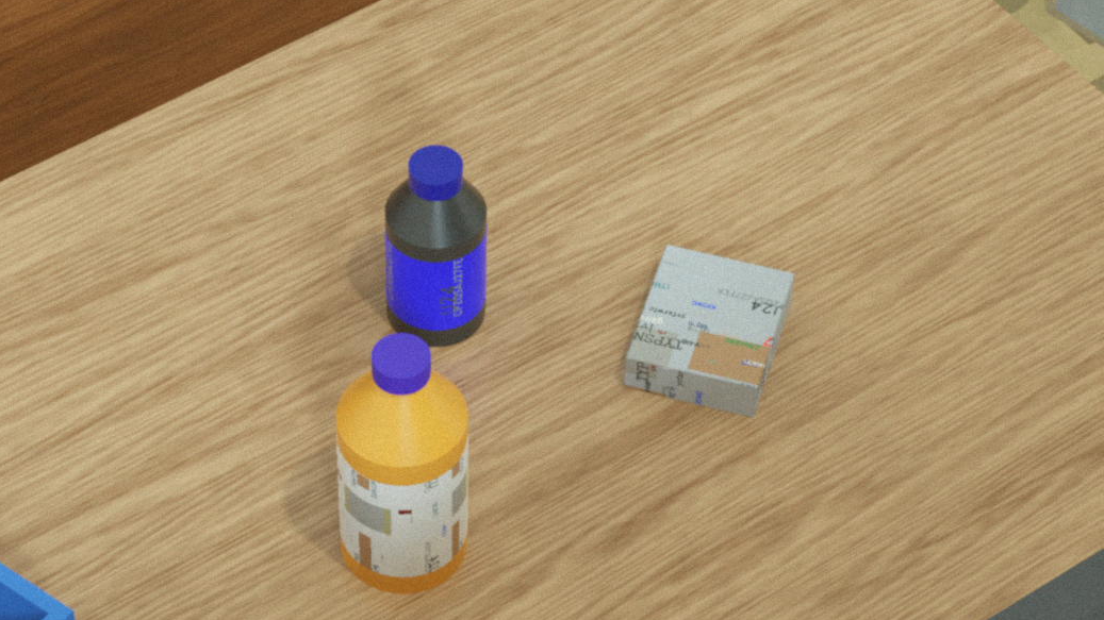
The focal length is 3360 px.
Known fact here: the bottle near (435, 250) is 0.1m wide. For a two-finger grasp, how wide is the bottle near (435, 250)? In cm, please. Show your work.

Actual span = 10.0 cm (as stated)
There's nothing to calculate: the width is 10.0 cm.
